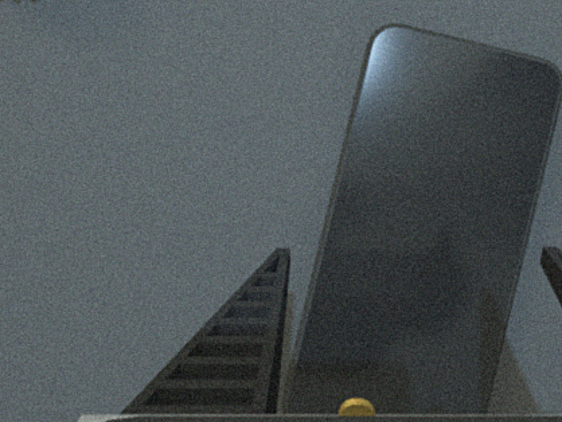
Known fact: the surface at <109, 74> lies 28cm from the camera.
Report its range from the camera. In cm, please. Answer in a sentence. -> Relative to the camera, the surface at <109, 74> sits at a depth of 28cm.
